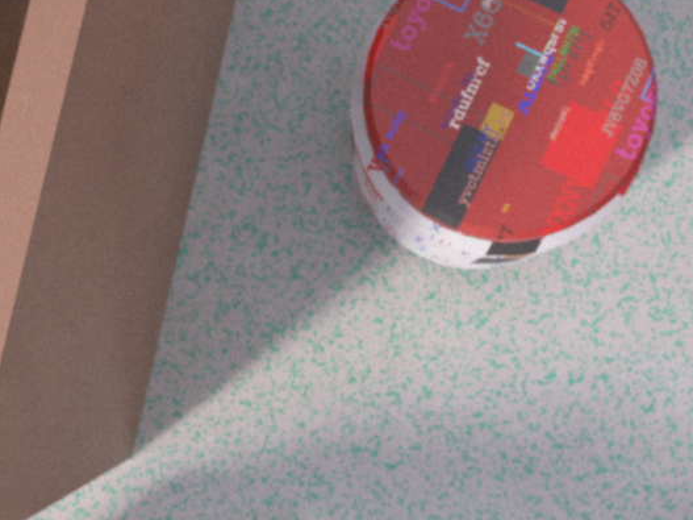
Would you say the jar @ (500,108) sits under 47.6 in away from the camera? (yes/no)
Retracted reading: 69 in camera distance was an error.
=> Yes
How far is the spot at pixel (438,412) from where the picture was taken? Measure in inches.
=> About 15 in
